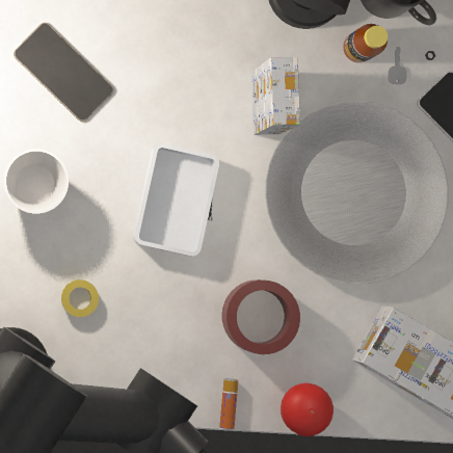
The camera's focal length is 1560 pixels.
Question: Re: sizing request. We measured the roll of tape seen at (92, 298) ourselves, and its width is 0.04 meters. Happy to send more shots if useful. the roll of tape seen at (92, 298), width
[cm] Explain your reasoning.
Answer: Physical size = 4.0 cm (given)
No estimate is needed, so the answer is 4.0 cm.
